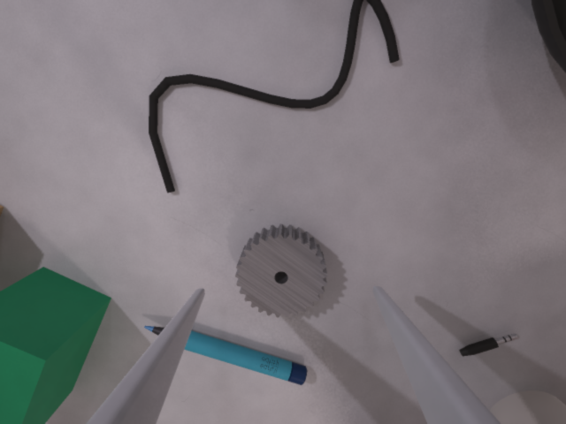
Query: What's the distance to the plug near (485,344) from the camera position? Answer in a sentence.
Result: In camera coordinates, the plug near (485,344) has a depth of 20.2 cm.
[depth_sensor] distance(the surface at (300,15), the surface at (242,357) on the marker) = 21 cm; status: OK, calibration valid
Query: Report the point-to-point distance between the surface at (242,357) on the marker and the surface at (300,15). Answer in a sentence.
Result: Measured point to point, the surface at (242,357) on the marker and the surface at (300,15) are 21 cm apart.
